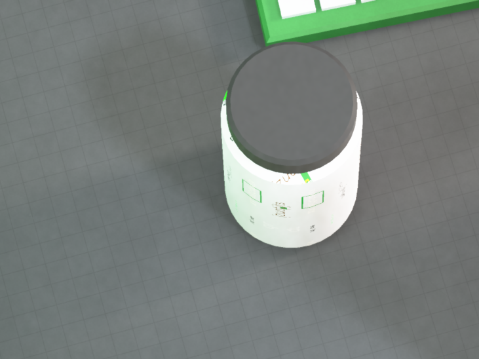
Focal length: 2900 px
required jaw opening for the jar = 6 centimetres.
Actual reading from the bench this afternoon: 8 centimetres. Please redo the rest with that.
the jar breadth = 8 centimetres.
